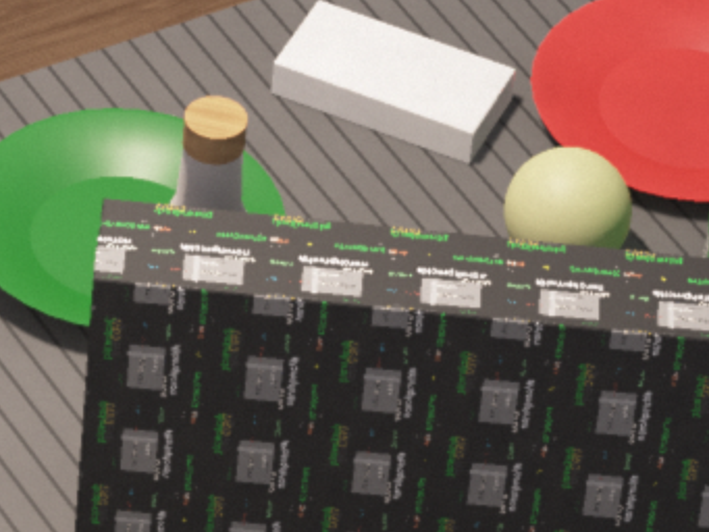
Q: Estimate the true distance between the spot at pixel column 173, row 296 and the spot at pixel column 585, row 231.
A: approx. 1.2 feet
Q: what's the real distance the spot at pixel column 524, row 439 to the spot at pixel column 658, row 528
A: approx. 0.3 feet
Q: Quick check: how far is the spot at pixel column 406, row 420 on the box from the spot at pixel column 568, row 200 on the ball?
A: approx. 0.9 feet
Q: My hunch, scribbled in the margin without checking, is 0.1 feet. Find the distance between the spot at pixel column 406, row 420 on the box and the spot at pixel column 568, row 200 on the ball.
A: approx. 0.9 feet
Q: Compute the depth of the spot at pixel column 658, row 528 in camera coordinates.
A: approx. 9.2 feet
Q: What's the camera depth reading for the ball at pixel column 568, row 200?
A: approx. 9.9 feet
